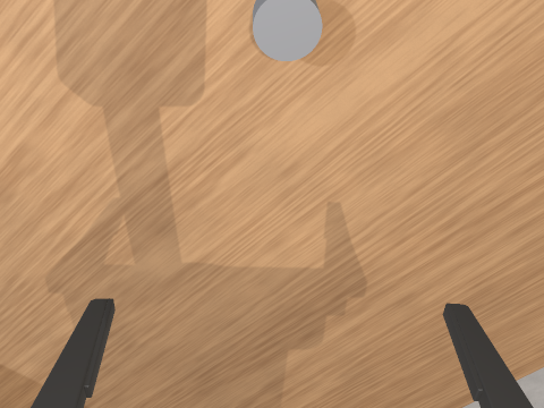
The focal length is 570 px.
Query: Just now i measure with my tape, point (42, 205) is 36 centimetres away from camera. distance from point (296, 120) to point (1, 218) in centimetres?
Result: 20 centimetres
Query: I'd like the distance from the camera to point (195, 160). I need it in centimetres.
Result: 34.4 centimetres
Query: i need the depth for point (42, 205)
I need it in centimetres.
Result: 36 centimetres
